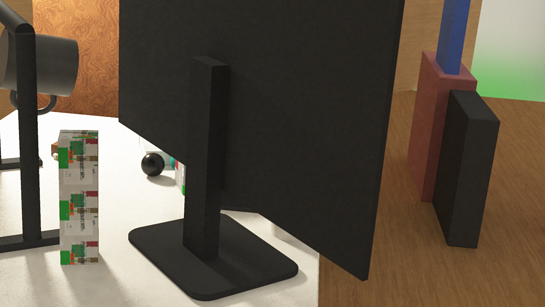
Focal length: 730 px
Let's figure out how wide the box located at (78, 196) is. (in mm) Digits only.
50

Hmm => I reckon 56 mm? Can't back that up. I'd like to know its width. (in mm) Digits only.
50

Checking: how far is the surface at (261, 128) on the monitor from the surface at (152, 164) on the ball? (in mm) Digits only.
443

